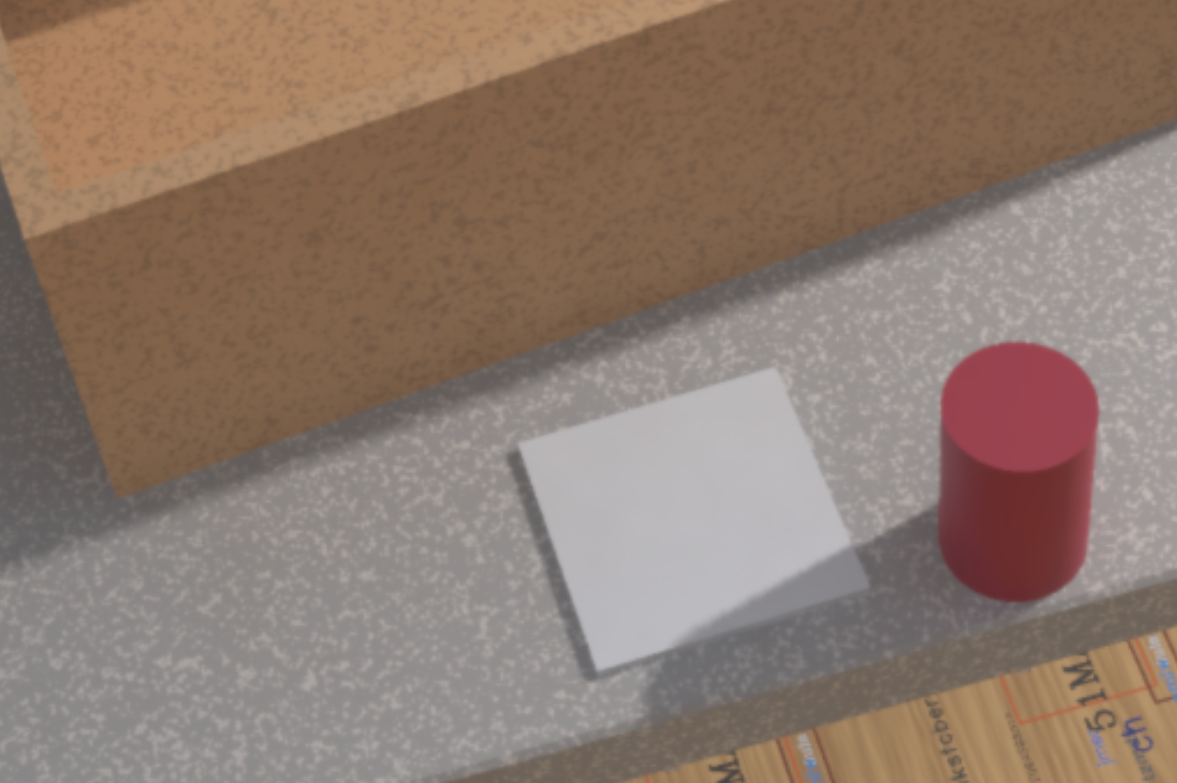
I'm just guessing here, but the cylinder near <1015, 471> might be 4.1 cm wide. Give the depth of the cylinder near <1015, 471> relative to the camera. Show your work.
Actual span ≈ 3.9 cm
Edges: (939, 468), (1092, 474)
Apparent span = √((1092 − 939)² + (474 − 468)²) = 153 px
Focal length ≈ 2980 px
Depth = focal length × actual span ÷ apparent span = 2980 × 3.9 ÷ 153 = 76.0 cm
